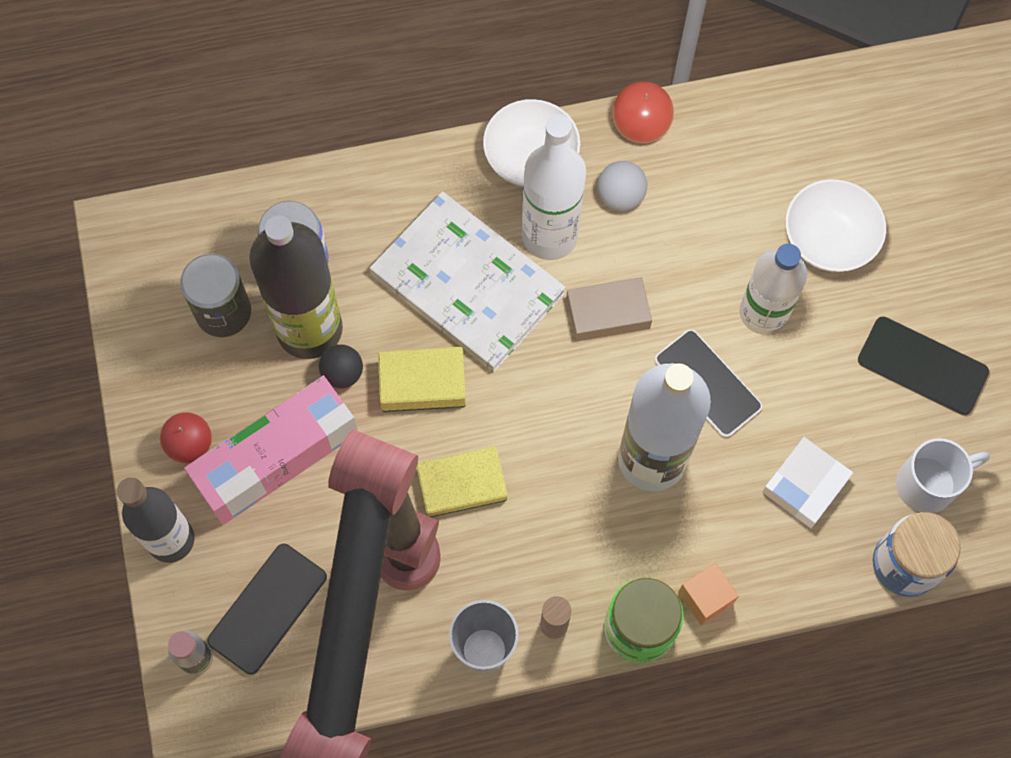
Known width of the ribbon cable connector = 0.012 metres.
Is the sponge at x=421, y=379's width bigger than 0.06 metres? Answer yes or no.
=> Yes.
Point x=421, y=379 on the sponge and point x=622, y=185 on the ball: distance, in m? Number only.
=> 0.37
